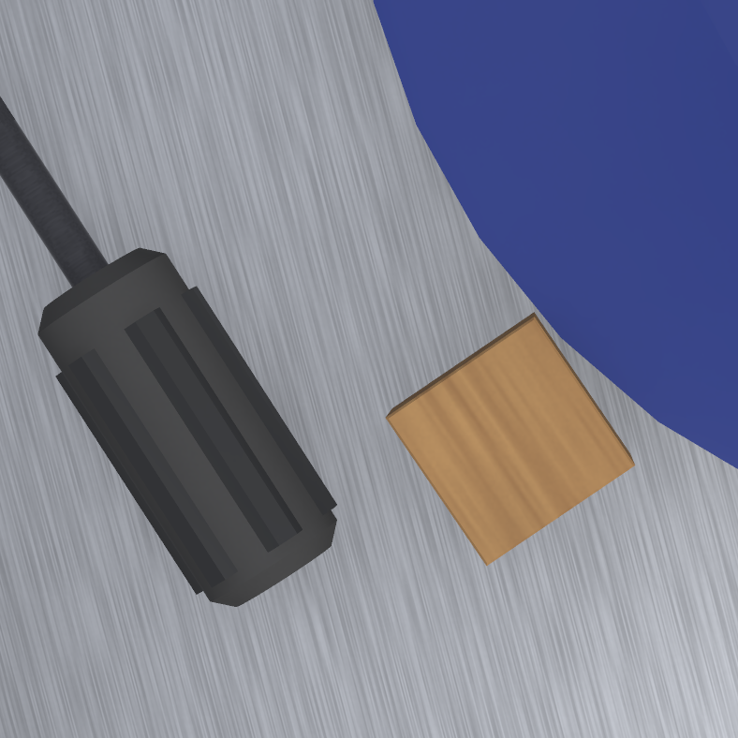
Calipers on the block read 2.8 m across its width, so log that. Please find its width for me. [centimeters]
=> 2.8 m can't be right. It looks like about 2.8 cm.
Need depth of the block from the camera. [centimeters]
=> 55 cm
